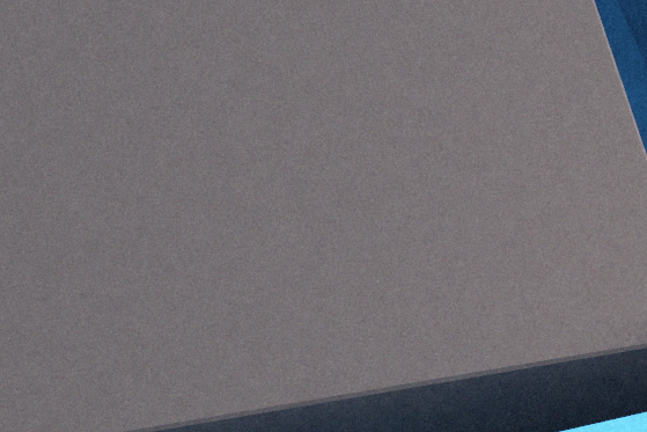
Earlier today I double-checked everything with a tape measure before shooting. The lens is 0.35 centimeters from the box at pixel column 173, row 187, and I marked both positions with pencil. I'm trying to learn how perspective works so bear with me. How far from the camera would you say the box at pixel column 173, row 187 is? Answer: 0.35 centimeters can't be right. It looks like about 61.7 centimeters.
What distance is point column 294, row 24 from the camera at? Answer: 64.6 centimeters
